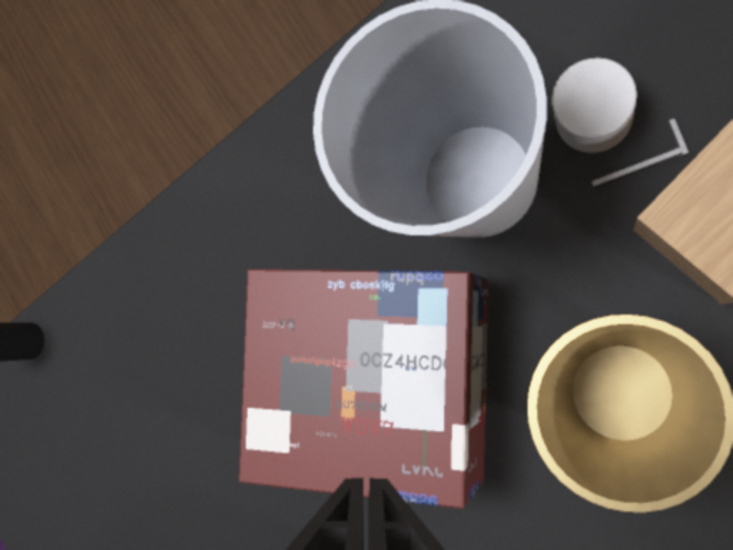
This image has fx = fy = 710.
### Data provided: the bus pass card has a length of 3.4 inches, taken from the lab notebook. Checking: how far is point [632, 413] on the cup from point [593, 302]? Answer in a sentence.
A string stretched from point [632, 413] on the cup to point [593, 302] would measure 2.1 inches.

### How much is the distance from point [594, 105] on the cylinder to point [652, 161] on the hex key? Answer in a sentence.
In the real scene, point [594, 105] on the cylinder and point [652, 161] on the hex key are separated by 1.6 inches, point to point.

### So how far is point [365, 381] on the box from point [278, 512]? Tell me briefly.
Straight-line distance, point [365, 381] on the box to point [278, 512]: 4.5 inches.

